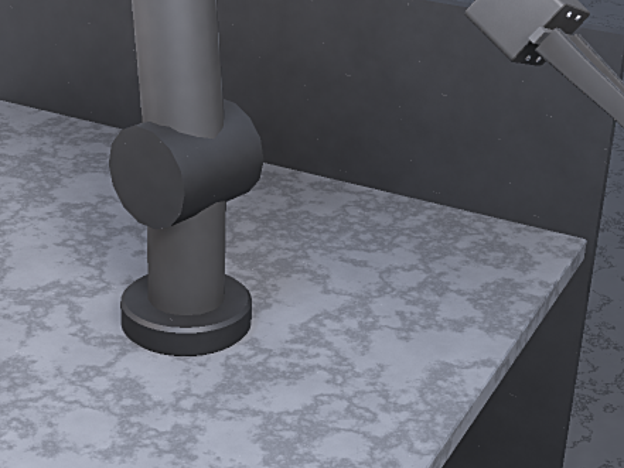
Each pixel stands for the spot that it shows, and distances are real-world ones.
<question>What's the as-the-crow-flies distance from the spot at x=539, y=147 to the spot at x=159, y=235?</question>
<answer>approx. 0.55 m</answer>
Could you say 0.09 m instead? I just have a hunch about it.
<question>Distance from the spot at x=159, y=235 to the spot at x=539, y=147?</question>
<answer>approx. 0.55 m</answer>
